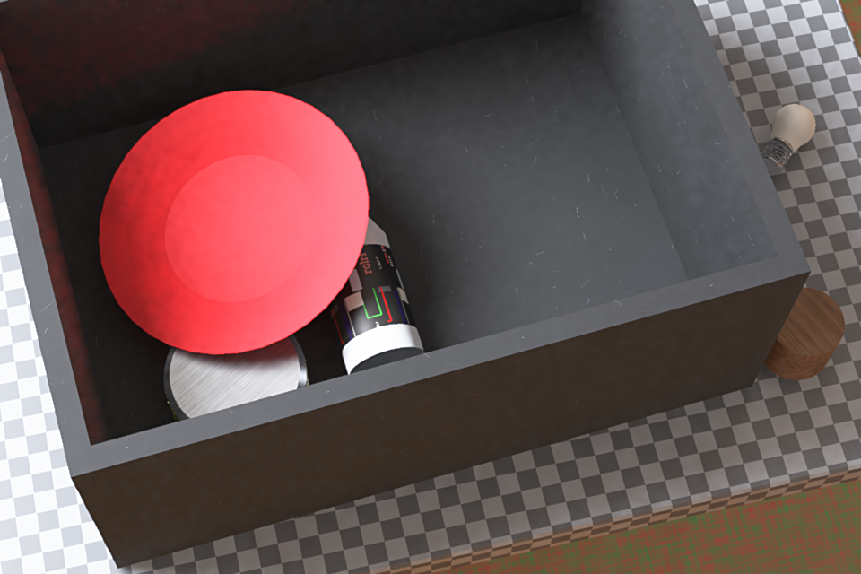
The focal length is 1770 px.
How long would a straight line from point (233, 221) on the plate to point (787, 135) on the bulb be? About 36.1 centimeters.
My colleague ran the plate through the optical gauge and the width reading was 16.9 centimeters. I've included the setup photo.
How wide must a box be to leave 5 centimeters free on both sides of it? 26.9 centimeters.
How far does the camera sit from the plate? About 108.2 centimeters.
